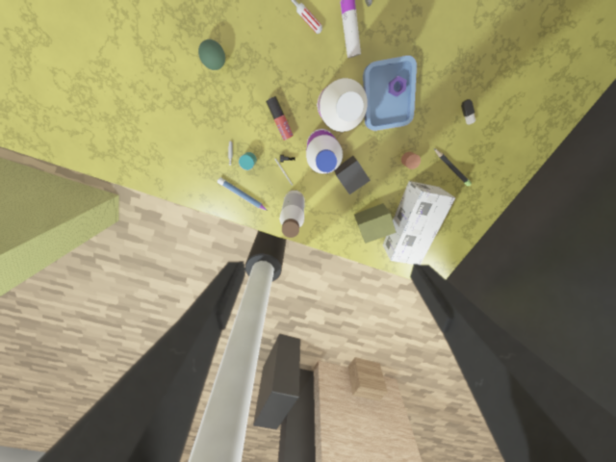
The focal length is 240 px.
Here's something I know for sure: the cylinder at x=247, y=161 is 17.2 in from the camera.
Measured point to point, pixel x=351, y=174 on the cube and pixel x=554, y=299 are 17.7 in apart.
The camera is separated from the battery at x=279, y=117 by 16.2 in.
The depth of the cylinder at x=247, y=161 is 17.2 in.
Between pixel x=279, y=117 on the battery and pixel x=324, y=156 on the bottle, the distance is 5.8 in.
